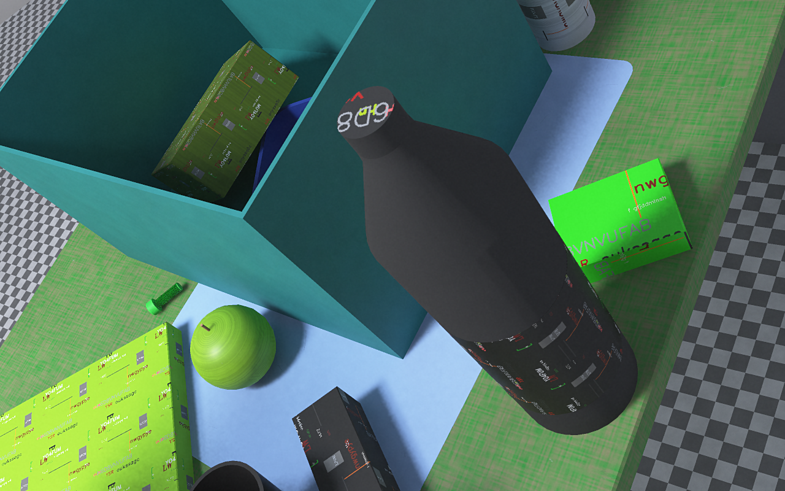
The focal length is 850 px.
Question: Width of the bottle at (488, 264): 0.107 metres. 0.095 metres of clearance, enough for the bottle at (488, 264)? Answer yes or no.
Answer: No.

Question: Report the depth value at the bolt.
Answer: 1.106 metres.

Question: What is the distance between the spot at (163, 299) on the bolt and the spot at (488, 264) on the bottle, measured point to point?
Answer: 0.668 metres.

